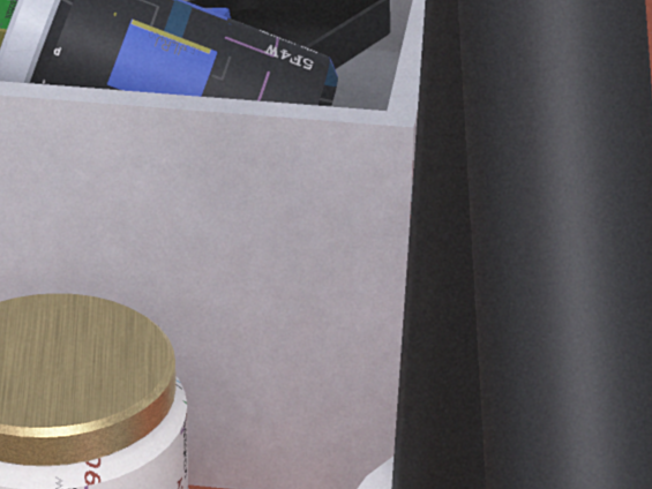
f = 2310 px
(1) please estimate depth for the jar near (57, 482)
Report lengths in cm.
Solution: Roughly 72.6 cm.
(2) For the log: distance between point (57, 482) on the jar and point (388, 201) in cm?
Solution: Roughly 18.3 cm.
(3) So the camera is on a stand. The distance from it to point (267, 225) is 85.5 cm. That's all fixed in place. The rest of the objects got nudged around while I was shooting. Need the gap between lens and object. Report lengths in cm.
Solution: 85.5 cm.
